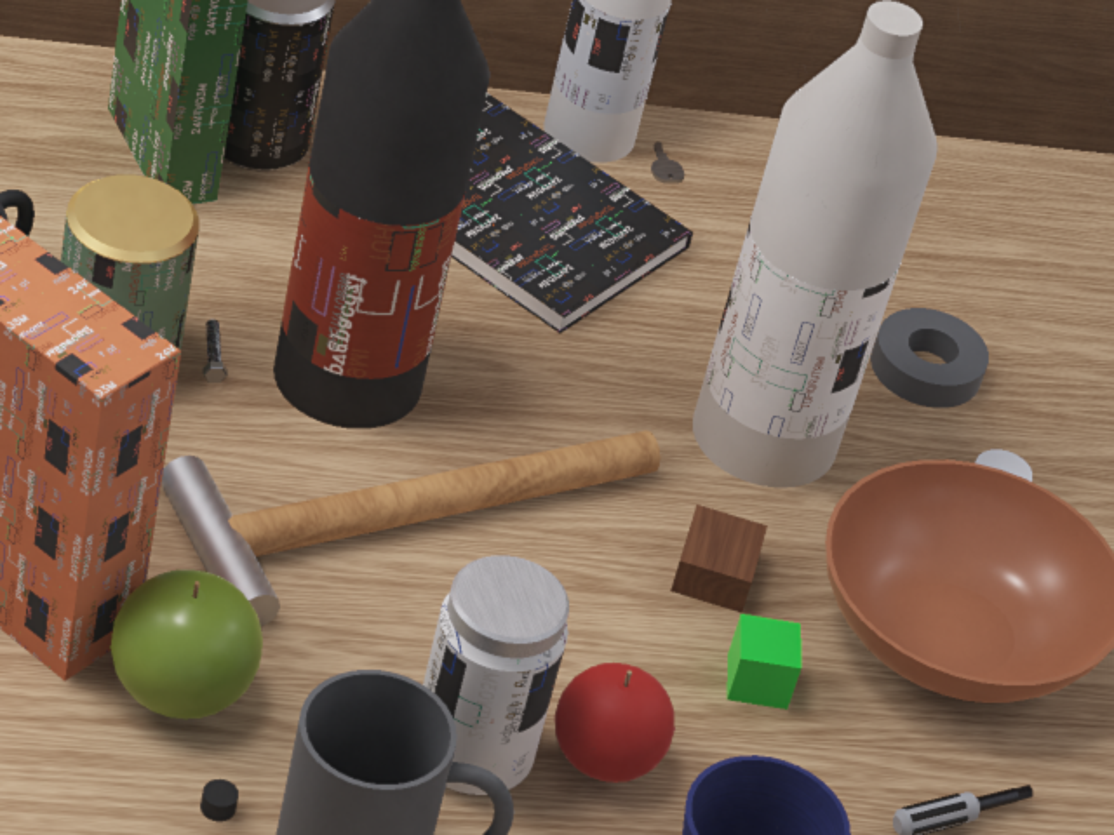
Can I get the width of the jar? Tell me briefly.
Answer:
About 0.06 m across.
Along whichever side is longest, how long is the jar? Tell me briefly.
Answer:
0.11 m, roughly.
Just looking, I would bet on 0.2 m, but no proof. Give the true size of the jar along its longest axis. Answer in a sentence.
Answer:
That's around 0.11 m.
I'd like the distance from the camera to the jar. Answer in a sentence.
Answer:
Its depth is about 1.73 m.
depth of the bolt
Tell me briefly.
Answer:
Around 1.99 m.
